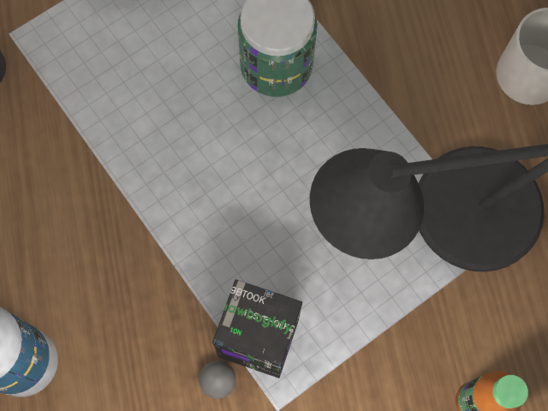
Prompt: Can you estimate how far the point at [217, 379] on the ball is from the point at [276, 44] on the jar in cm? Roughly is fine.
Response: Around 36cm

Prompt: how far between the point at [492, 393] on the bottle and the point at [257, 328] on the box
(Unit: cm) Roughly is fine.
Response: Around 23cm

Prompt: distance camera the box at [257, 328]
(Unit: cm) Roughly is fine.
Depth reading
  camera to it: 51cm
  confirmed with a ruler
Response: 51cm

